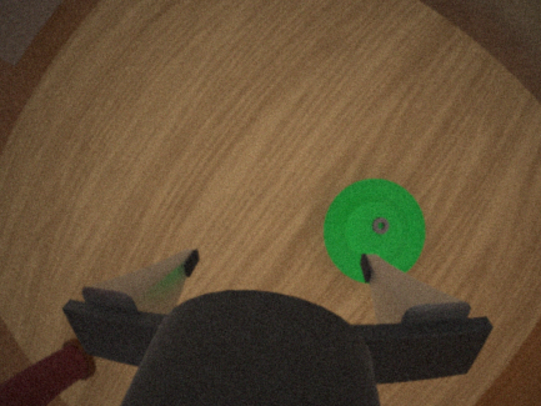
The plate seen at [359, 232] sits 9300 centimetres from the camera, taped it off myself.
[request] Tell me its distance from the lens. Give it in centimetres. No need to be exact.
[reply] 9300 centimetres can't be right. It looks like about 40 centimetres.
